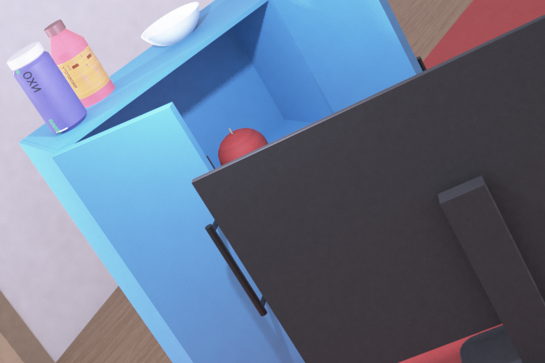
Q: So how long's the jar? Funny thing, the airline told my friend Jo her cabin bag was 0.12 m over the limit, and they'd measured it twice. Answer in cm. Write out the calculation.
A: Depth ≈ 144.6 cm
Edges: (21, 49), (73, 128)
Span in pixels = √((73 − 21)² + (128 − 49)²) = 95 px
Focal length ≈ 1020 px
Physical span = depth × span in pixels ÷ focal length = 144.6 × 95 ÷ 1020 = 13.5 cm
